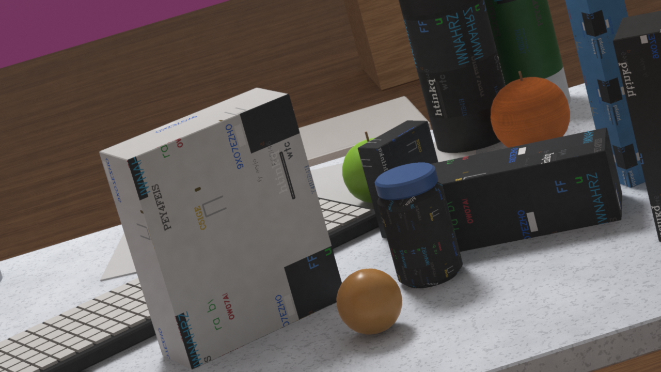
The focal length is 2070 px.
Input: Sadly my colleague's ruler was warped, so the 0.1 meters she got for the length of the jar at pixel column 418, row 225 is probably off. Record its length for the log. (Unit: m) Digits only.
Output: 0.11
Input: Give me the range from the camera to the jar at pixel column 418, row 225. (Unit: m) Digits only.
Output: 1.83
